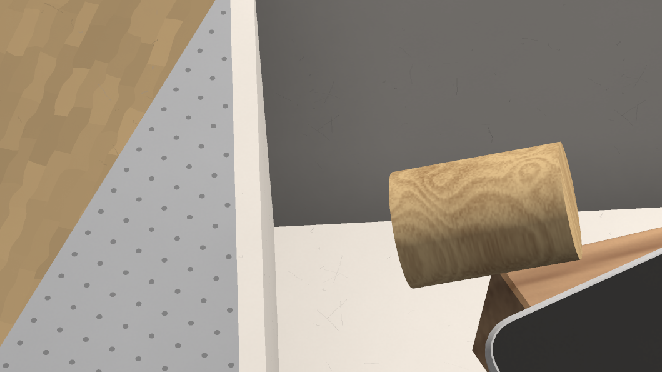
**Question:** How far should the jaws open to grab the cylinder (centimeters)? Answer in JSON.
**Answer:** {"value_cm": 3.1}

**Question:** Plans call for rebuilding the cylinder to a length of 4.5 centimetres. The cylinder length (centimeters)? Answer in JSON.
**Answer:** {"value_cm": 4.9}

